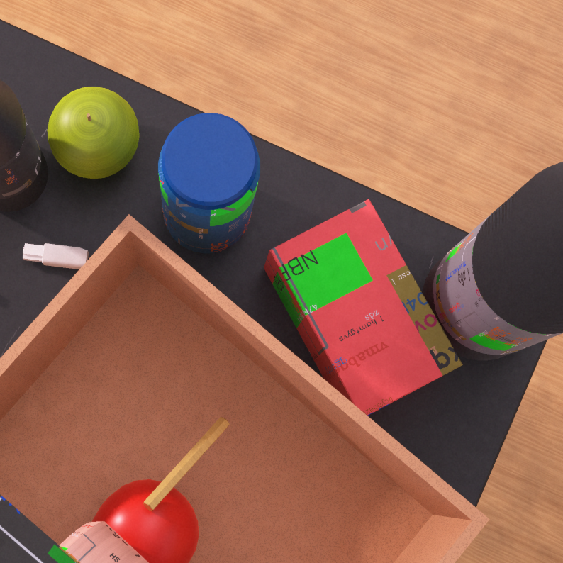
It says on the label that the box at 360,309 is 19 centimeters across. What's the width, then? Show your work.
Physical span ≈ 19.0 cm (your figure)
No estimate is needed, so the answer is 19.0 cm.
